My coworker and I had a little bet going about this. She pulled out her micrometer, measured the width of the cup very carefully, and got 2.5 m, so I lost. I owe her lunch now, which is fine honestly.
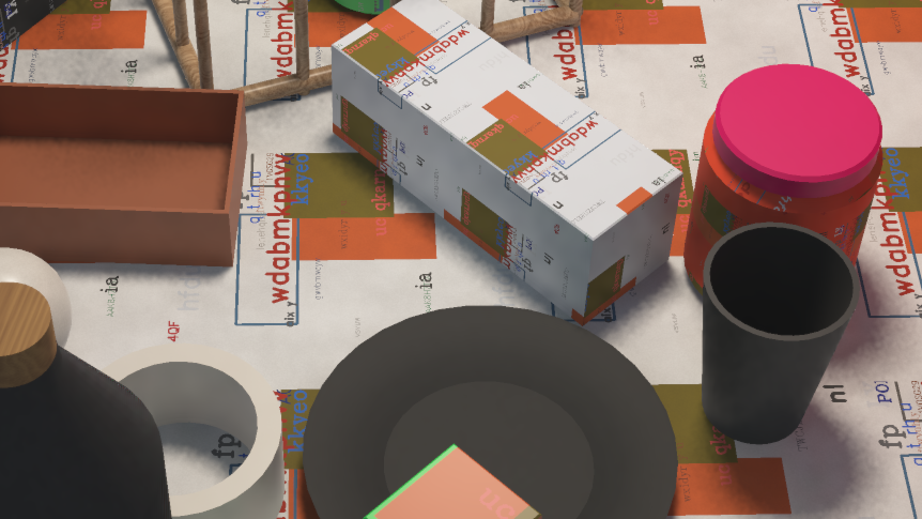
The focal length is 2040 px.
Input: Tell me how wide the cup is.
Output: 2.5 m can't be right. It looks like about 2.5 inches.
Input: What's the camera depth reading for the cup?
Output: 38.9 inches
